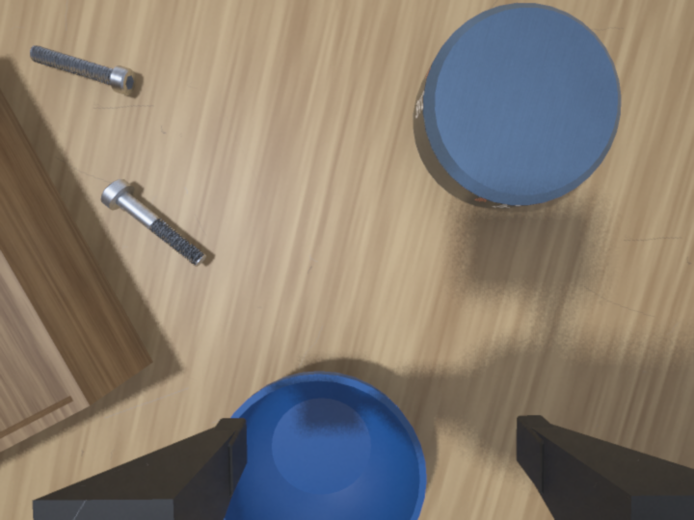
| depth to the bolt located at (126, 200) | 0.205m |
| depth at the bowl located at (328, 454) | 0.222m |
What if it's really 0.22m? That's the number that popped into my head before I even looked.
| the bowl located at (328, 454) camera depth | 0.222m |
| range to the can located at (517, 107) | 0.182m |
